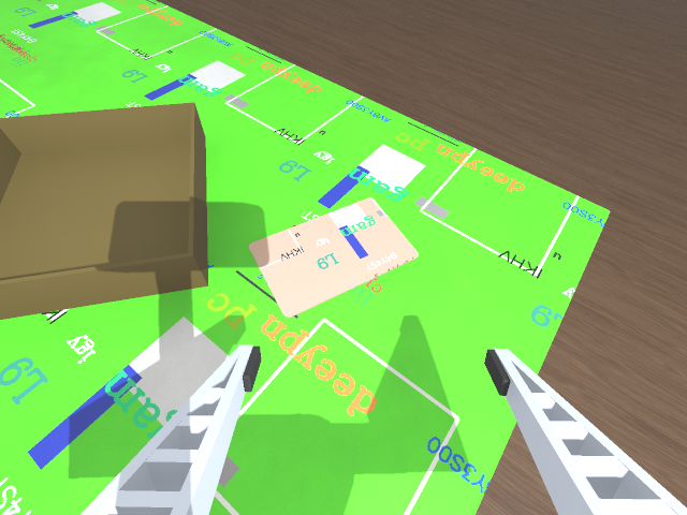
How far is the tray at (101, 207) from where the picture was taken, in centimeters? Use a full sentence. The distance between the lens and the tray at (101, 207) is 22 centimeters.
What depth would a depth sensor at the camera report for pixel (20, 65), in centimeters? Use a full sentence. Pixel (20, 65) has a depth from the camera of 31.1 centimeters.
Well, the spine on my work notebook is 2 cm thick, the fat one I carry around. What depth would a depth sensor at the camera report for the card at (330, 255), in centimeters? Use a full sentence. The camera sees the card at (330, 255) at a depth of 21 centimeters.
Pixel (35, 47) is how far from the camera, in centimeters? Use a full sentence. Pixel (35, 47) sits 32.9 centimeters from the camera.
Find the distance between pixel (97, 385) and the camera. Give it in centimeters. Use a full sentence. Along the camera's viewing axis, pixel (97, 385) is 16.3 centimeters out.
